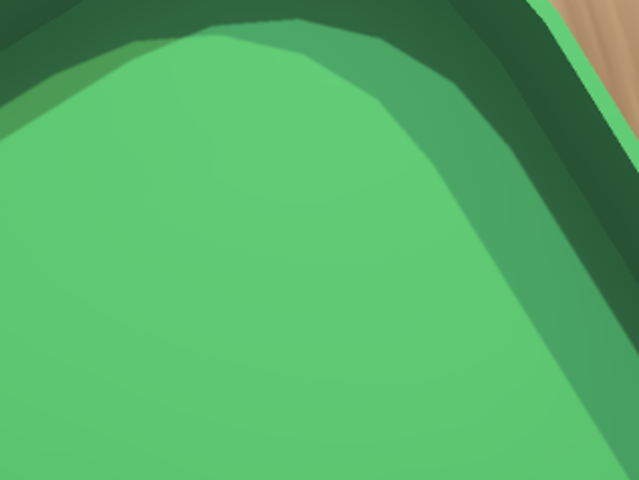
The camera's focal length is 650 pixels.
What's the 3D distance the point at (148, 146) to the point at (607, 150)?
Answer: ~7.5 cm
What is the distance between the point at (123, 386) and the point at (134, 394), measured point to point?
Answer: ~0.2 cm
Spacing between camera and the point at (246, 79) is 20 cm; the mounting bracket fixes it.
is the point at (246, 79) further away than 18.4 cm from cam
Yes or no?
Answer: yes
